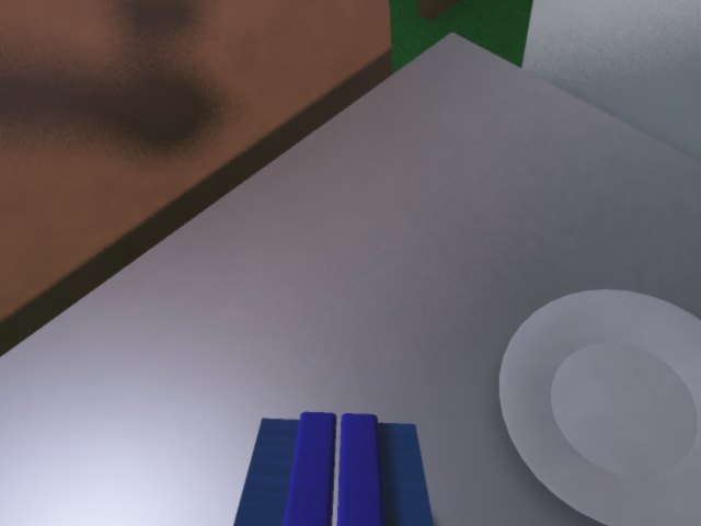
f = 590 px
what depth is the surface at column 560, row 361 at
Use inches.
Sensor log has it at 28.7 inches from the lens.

28.7 inches

